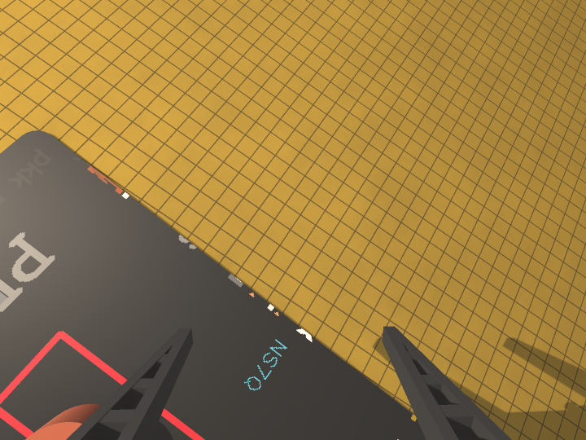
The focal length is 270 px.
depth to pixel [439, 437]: 6 centimetres
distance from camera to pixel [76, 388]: 15 centimetres
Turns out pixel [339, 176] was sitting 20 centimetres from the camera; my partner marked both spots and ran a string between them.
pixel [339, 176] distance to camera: 20 centimetres
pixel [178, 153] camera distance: 18 centimetres
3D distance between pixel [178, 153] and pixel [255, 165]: 5 centimetres
